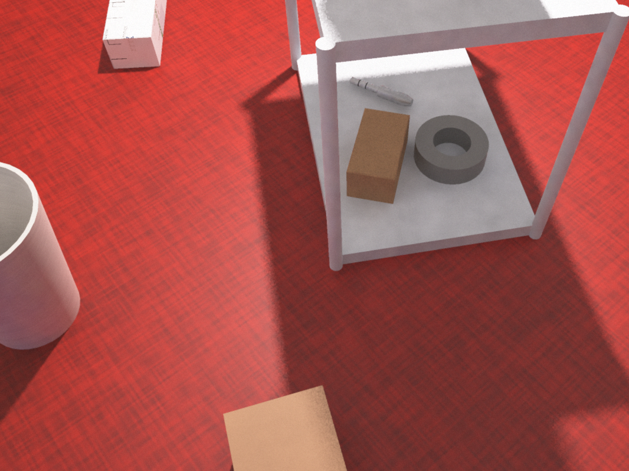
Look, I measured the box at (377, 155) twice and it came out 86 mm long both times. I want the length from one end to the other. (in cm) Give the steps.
True size = 8.6 cm, as given
Answer: 8.6 cm
